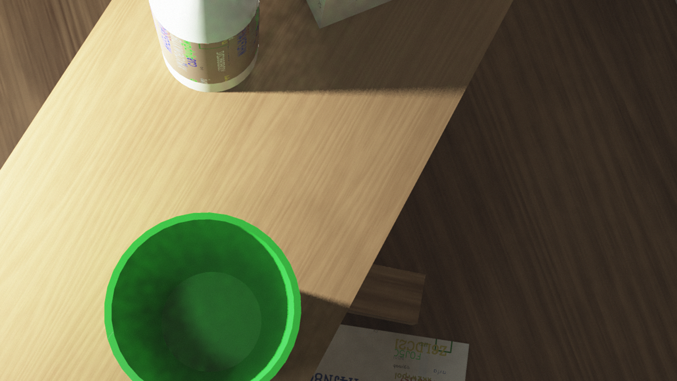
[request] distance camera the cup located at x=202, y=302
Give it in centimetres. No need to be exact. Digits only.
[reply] 47
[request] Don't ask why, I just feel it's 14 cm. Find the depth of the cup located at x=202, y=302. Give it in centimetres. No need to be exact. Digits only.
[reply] 47
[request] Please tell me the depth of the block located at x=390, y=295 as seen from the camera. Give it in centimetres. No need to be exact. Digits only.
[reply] 91
